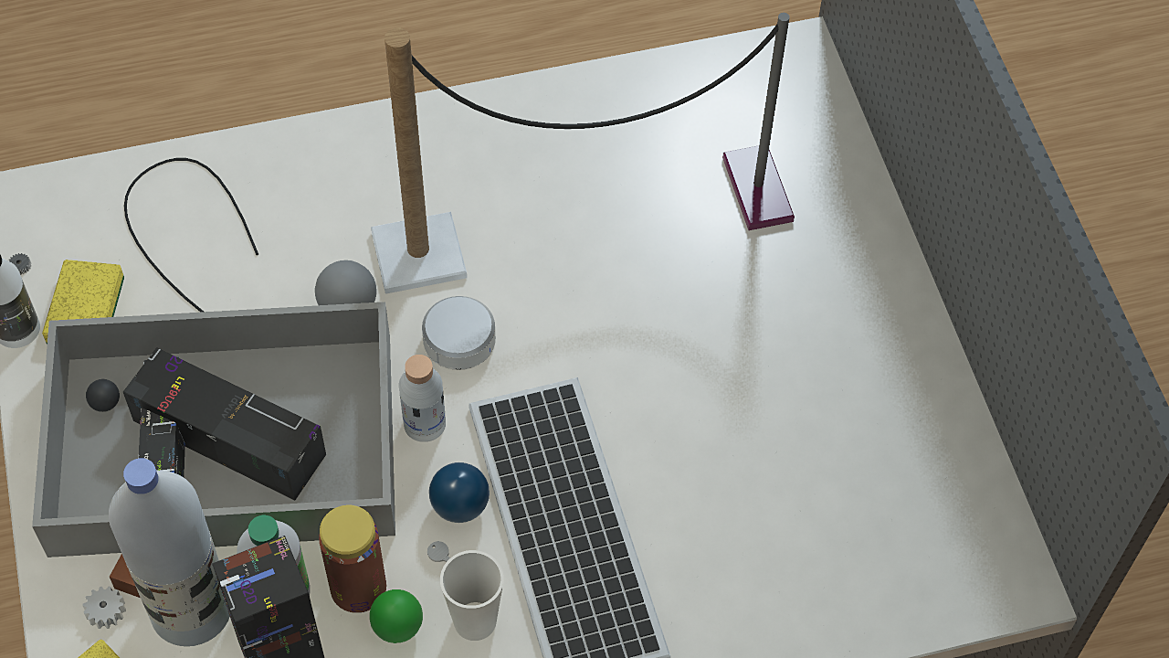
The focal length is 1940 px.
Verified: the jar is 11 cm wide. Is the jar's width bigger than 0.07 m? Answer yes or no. Yes
